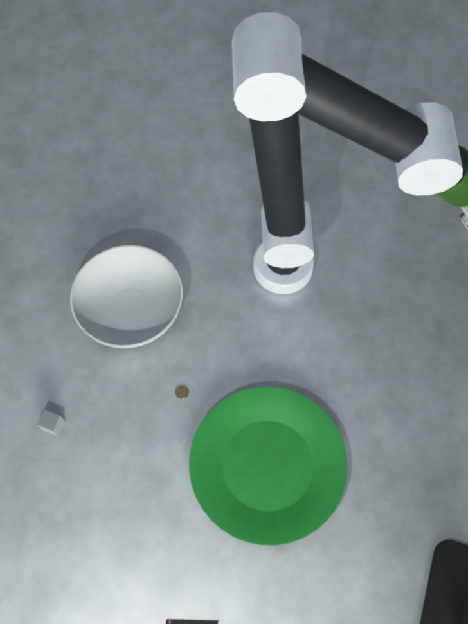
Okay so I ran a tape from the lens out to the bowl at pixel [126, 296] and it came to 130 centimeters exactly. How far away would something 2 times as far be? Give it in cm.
It works out to 260 cm.
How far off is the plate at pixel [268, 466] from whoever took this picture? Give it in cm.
The depth is 117.4 cm.
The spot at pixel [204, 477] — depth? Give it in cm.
It's 115.7 cm away.
